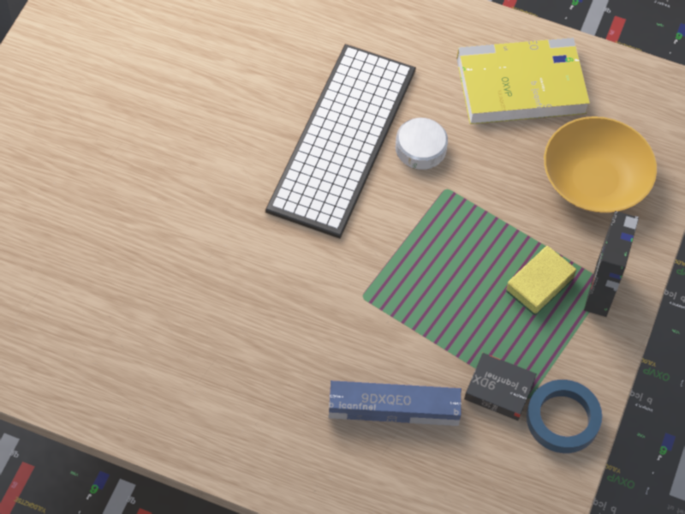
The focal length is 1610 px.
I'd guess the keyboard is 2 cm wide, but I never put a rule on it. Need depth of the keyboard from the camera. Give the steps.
Real size ≈ 13.1 cm
Edges: (306, 124), (377, 156)
Size in pixels = √((377 − 306)² + (156 − 124)²) = 78 px
Distance = focal length × real size ÷ size in pixels = 1610 × 13.1 ÷ 78 = 270.4 cm
